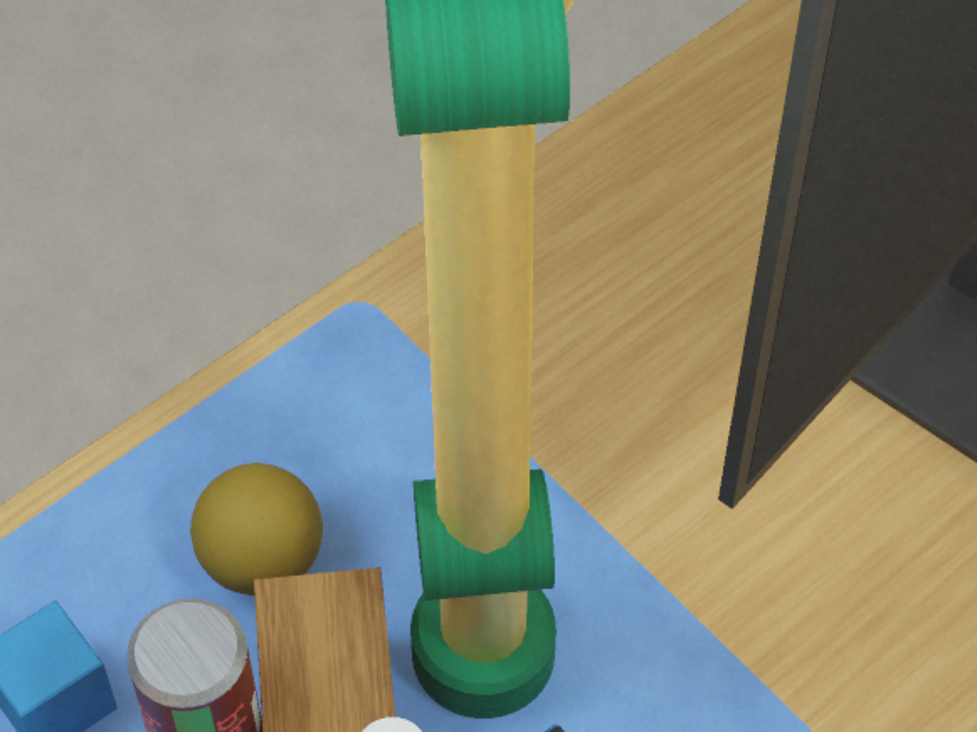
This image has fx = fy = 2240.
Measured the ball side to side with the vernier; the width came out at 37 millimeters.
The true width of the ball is 37 millimeters.
